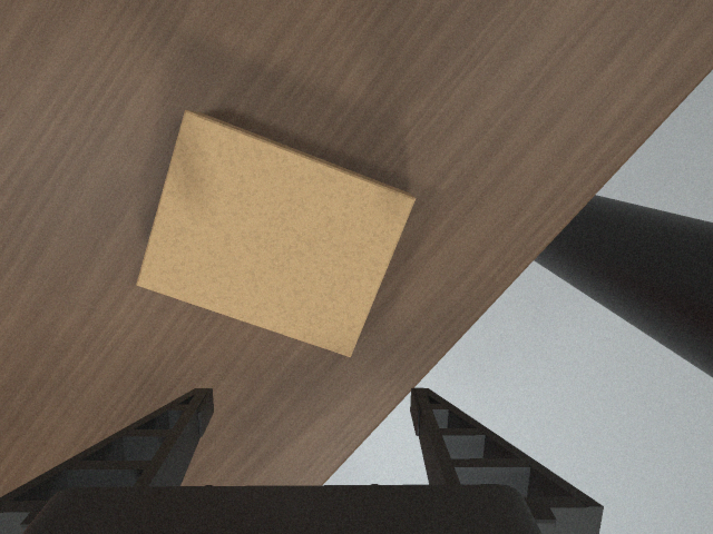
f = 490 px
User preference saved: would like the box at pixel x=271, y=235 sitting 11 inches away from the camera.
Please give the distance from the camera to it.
approximately 7.8 inches
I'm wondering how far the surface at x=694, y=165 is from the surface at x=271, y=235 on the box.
approximately 46.1 inches
